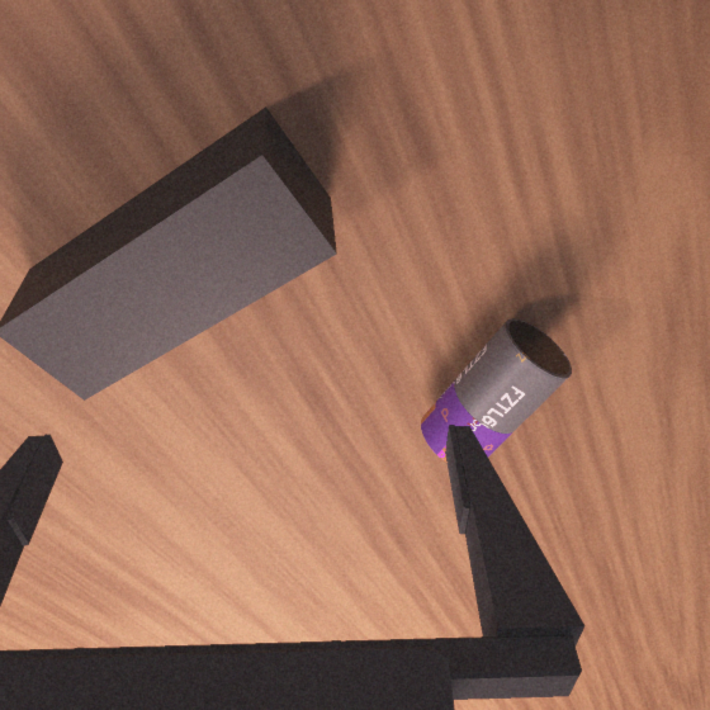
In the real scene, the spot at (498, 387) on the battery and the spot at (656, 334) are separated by 8.2 centimeters, point to point.
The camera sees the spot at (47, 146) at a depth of 20.4 centimeters.
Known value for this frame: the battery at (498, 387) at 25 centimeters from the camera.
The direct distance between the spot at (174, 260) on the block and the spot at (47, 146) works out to 6 centimeters.
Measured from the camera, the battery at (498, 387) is 25 centimeters away.
